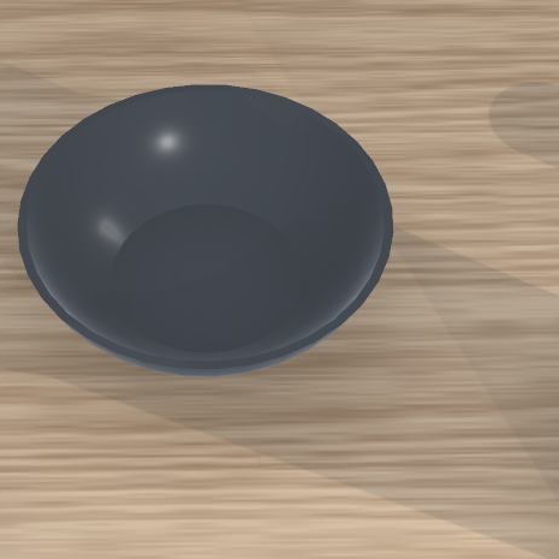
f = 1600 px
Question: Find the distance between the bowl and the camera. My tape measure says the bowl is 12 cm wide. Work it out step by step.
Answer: Physical size ≈ 12.0 cm, as given
Endpoints: (18, 230), (392, 230)
Size in pixels = 392 - 18 = 374 px
Depth = focal length × physical size / size in pixels = 1600 × 12.0 / 374 = 51.3 cm
